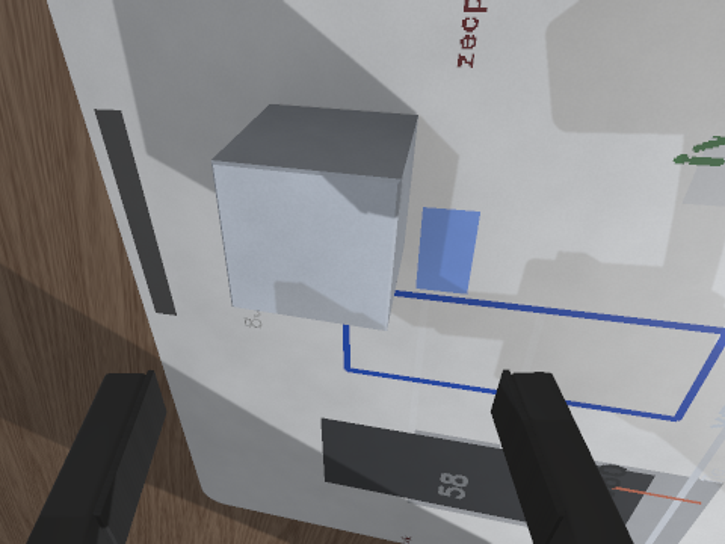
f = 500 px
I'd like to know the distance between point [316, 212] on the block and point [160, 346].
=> 0.162 metres
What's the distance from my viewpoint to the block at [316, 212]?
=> 0.131 metres
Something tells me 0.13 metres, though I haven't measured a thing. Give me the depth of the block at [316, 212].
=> 0.131 metres
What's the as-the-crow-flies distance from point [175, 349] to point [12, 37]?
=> 0.151 metres
